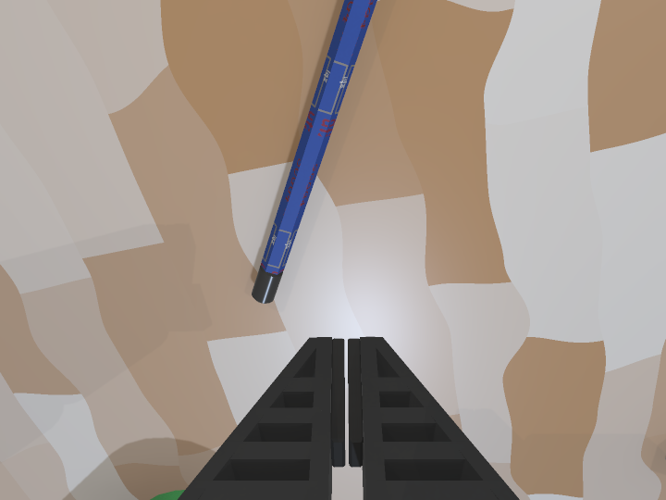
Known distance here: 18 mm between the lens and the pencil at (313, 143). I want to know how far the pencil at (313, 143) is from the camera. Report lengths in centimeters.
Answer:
18 mm can't be right. It looks like about 17.9 centimetres.
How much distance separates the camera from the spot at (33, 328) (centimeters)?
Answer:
22.9 centimetres
